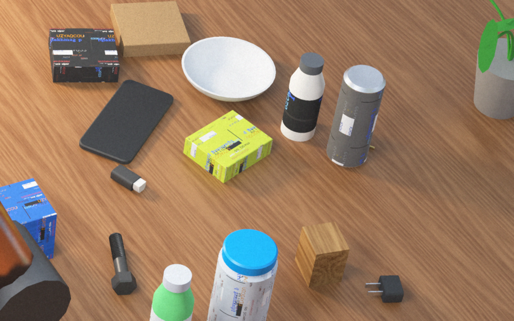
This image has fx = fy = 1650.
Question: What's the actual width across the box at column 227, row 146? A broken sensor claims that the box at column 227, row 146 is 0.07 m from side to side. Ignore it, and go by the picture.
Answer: Around 0.09 m.

